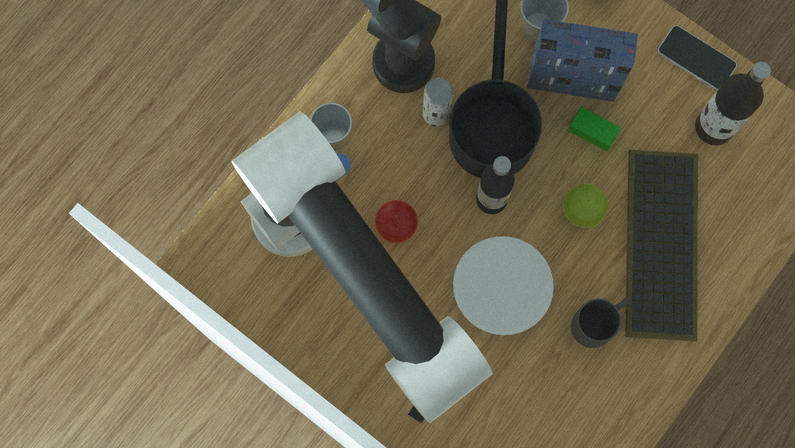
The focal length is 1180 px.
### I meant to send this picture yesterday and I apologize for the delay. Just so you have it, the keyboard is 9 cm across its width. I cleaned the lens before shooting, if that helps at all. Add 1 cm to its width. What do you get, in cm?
10

